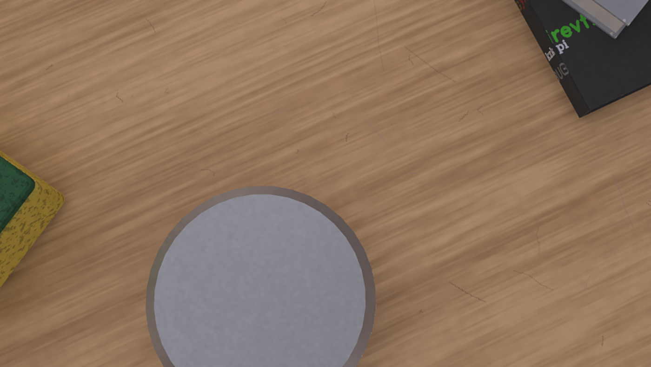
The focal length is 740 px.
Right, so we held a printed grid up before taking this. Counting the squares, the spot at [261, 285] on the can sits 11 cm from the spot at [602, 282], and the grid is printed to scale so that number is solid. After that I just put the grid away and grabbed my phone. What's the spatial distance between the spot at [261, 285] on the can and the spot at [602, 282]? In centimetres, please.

11 cm

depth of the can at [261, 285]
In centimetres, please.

20.8 cm

